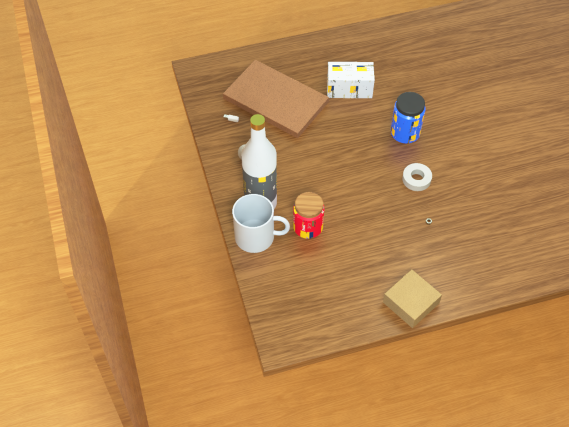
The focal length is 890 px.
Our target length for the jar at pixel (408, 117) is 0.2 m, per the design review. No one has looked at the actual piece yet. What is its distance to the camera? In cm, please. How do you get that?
Actual size ≈ 12.5 cm
Endpoints: (403, 142), (412, 92)
Apparent size = √((412 − 403)² + (142 − 92)²) = 51 px
Distance = focal length × actual size / apparent size = 890 × 12.5 / 51 = 218.1 cm
